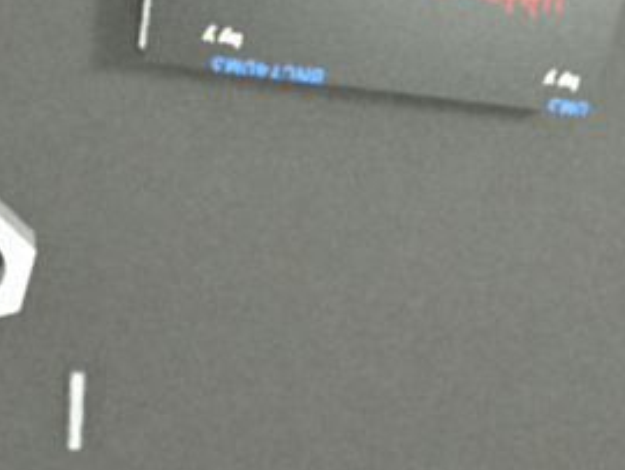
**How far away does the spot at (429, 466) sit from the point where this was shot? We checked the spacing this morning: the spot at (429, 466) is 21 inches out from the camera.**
21 inches

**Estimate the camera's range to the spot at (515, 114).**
~19 inches

